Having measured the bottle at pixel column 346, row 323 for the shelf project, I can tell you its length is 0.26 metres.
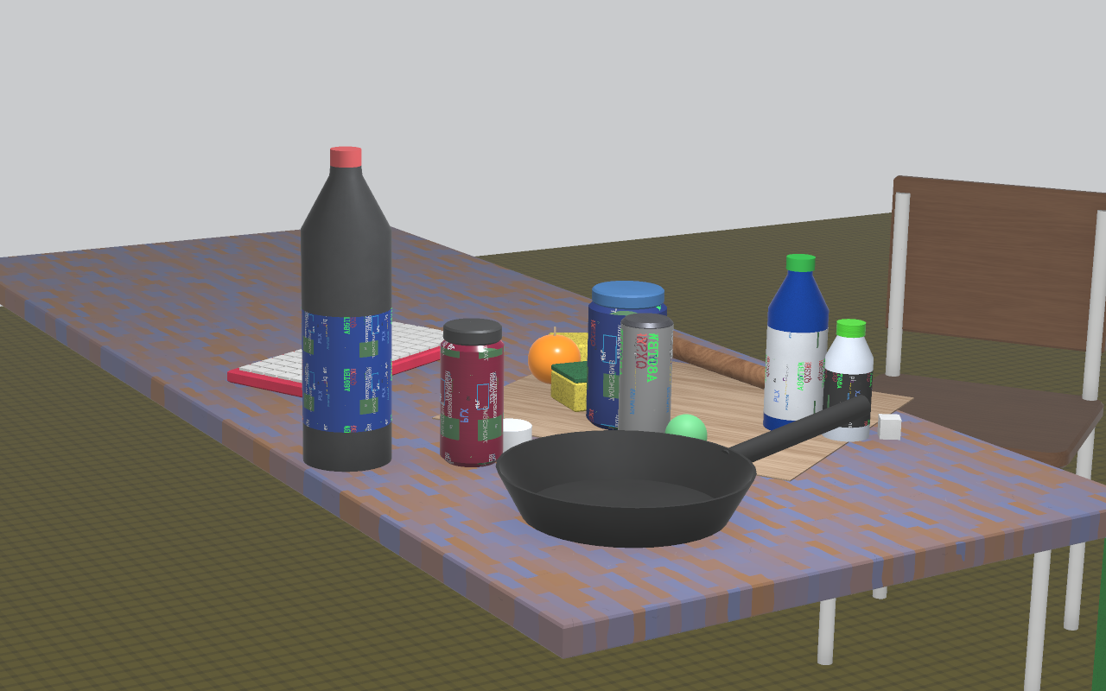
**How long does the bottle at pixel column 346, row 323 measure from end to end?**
0.26 metres.

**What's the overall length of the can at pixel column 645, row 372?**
0.1 metres.

